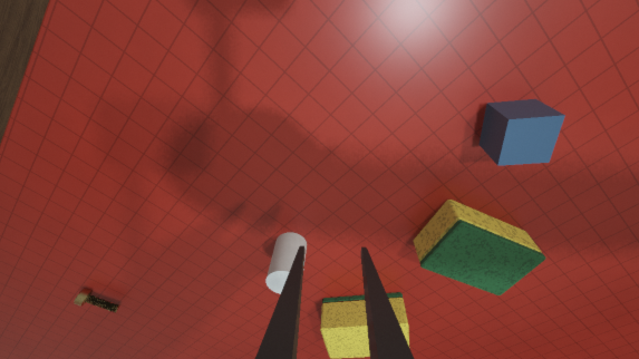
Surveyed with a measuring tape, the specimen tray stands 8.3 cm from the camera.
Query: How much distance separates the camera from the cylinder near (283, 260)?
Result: about 26.3 cm
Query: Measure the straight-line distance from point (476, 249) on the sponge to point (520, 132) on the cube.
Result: about 10.4 cm
